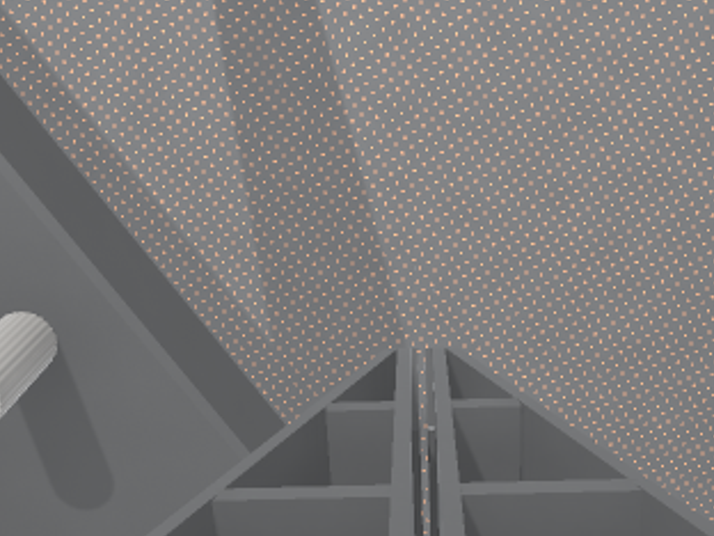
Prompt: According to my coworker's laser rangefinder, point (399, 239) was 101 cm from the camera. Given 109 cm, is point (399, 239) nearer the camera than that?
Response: Yes

